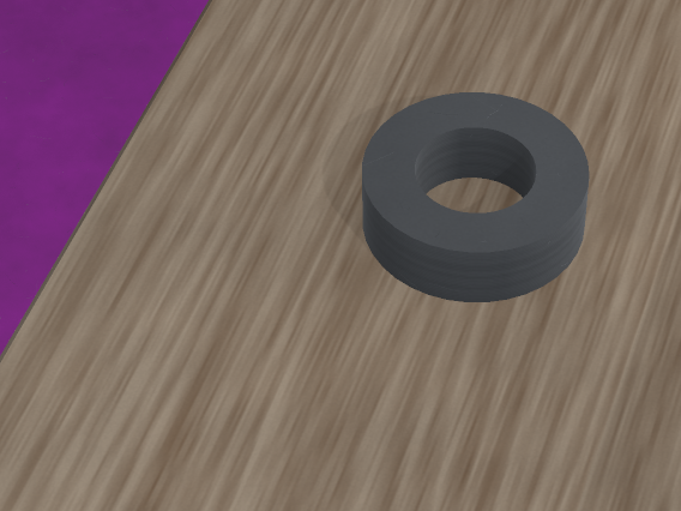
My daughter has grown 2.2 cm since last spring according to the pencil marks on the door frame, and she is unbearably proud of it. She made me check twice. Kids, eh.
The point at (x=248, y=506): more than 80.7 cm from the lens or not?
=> Nope.
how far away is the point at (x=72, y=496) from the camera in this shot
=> Approximately 55.3 cm.
